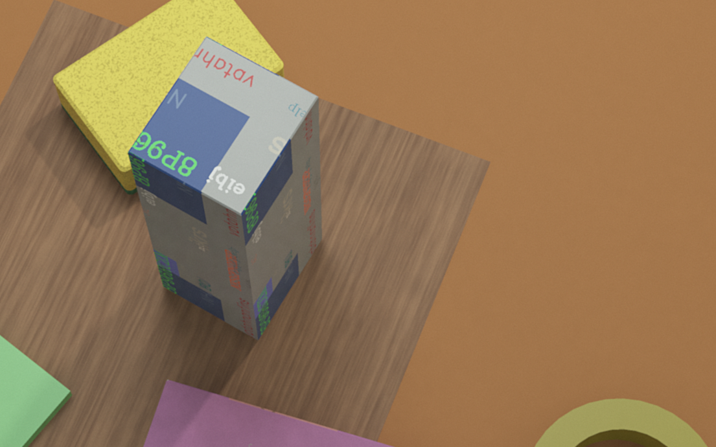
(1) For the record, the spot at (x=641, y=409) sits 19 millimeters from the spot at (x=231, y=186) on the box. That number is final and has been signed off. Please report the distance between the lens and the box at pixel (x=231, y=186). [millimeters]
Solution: ~946 millimeters
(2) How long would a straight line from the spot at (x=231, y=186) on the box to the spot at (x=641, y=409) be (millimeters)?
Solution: It looks closer to 292 millimeters, so I'd double-check that 19 millimeters.
